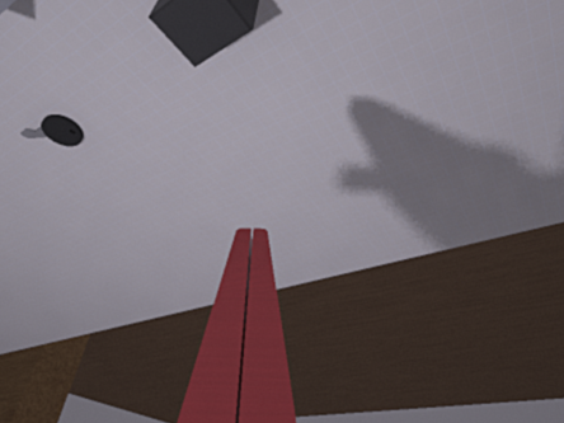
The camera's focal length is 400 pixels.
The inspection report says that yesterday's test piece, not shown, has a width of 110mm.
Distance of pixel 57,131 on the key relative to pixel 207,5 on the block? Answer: 171mm
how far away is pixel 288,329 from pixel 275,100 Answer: 2617mm
